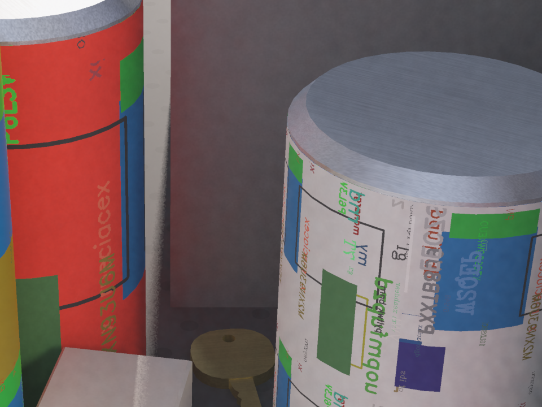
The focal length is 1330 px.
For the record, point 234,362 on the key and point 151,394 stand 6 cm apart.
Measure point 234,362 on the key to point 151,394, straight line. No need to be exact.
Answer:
I'll go with the given 6 cm.
